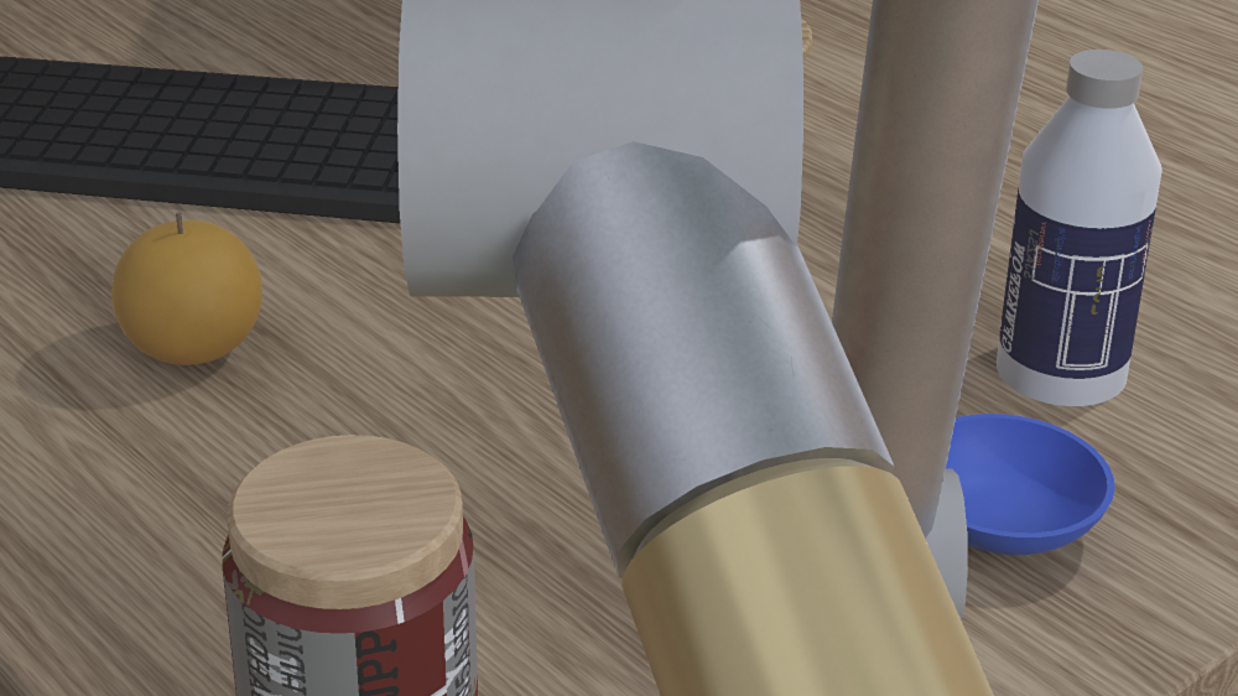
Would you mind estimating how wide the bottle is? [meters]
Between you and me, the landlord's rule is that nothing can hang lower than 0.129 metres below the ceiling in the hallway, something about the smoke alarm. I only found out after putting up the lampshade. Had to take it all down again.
0.058 metres.

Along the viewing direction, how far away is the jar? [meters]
0.656 metres.

